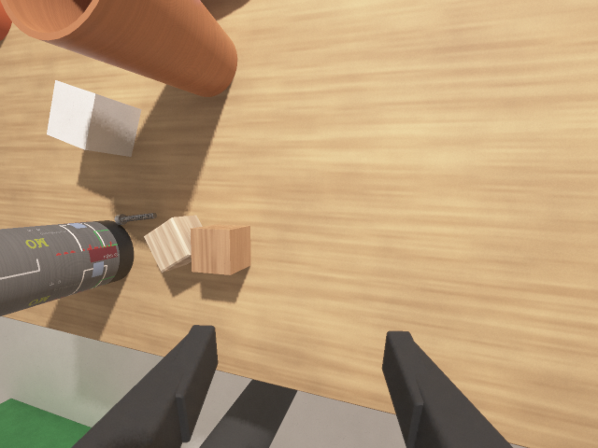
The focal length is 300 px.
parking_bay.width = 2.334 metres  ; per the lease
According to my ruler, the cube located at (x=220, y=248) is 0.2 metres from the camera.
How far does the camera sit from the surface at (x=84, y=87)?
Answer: 0.262 metres
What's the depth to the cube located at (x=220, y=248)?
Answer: 0.2 metres
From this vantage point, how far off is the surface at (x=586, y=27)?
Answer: 0.157 metres
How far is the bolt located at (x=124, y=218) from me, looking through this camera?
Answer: 0.252 metres
